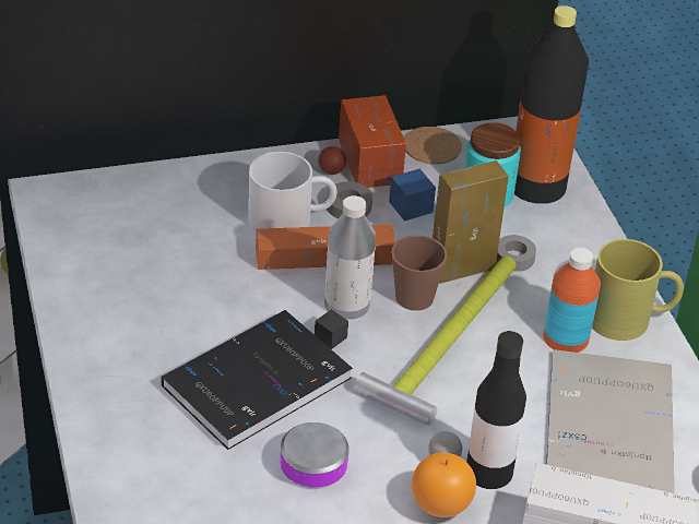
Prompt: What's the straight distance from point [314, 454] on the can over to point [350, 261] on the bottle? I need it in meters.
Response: 0.29

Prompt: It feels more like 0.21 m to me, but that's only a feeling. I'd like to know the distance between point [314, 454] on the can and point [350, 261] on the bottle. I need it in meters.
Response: 0.29

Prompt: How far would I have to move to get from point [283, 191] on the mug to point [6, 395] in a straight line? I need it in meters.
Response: 1.17

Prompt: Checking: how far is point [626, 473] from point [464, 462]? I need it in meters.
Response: 0.22

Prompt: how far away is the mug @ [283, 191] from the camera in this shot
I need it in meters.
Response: 2.41

